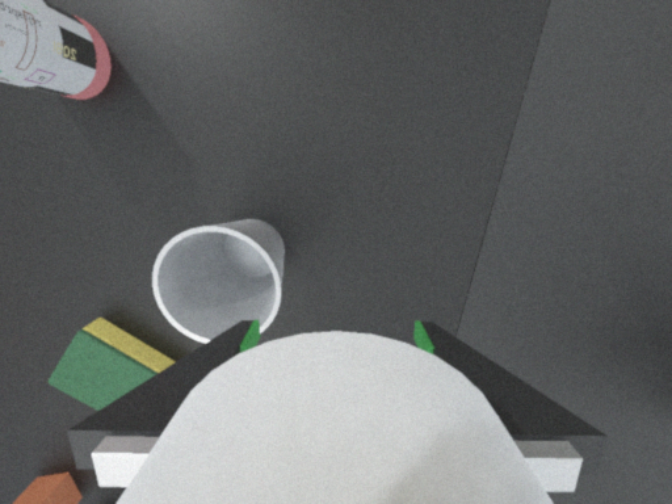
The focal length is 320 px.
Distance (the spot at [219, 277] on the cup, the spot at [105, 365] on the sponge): 0.14 meters
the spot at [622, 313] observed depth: 1.14 meters
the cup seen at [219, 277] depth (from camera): 0.27 meters
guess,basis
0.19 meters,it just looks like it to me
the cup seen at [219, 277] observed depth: 0.27 meters
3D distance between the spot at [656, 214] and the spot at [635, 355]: 0.54 meters
